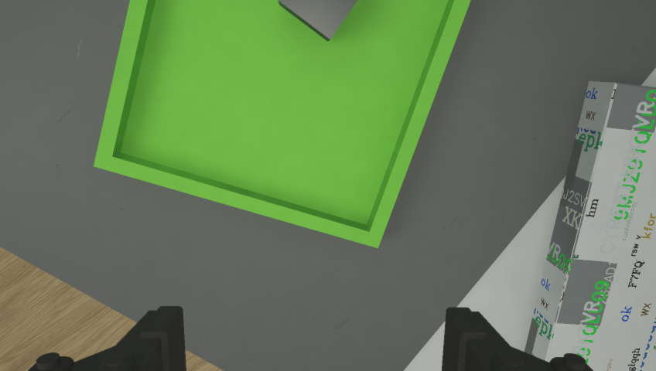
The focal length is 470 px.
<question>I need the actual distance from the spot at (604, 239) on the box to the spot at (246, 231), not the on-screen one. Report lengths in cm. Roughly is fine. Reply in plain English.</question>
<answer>The vector from the spot at (604, 239) on the box to the spot at (246, 231) has a length of 18 cm.</answer>
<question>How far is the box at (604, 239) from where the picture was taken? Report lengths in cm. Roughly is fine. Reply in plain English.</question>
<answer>Relative to the camera, the box at (604, 239) sits at a depth of 24 cm.</answer>
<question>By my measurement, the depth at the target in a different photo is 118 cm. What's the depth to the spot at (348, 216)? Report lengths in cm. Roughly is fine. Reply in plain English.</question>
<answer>The camera sees the spot at (348, 216) at a depth of 24 cm.</answer>
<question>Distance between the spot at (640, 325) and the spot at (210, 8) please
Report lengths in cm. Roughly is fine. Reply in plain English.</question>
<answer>From the spot at (640, 325) to the spot at (210, 8) it is 27 cm.</answer>
